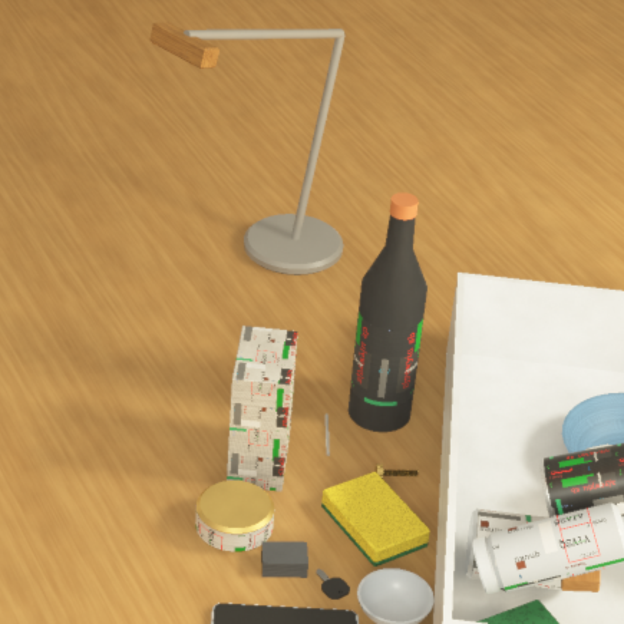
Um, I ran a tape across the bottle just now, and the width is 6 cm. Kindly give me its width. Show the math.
Real size ≈ 6.0 cm (from the question)
Answer: 6.0 cm
